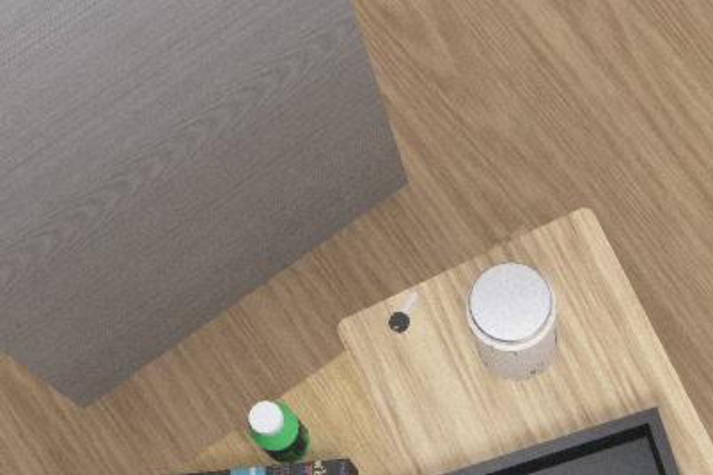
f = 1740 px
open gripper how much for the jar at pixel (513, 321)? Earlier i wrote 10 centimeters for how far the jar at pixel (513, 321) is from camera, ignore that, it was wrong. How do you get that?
Distance ≈ 161.5 cm
Edges: (469, 321), (557, 321)
Size in pixels = 557 − 469 = 88 px
True size = distance × size in pixels ÷ focal length = 161.5 × 88 ÷ 1740 = 8.2 cm
